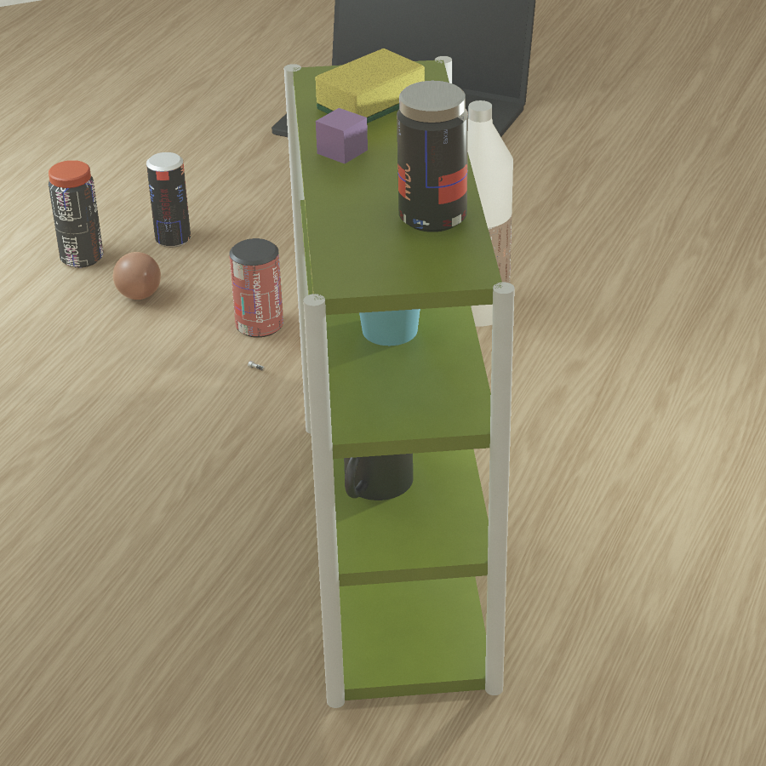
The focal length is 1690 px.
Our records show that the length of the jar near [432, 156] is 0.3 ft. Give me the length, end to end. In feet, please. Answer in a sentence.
Along its longest axis, the jar near [432, 156] measures 0.3 ft.

